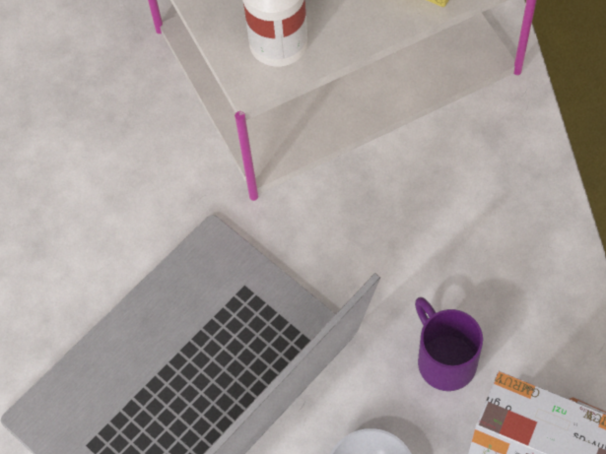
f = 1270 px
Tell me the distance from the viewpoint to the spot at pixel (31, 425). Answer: roughly 1.49 meters
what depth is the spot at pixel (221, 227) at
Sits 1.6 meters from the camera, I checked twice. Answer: 1.6 meters
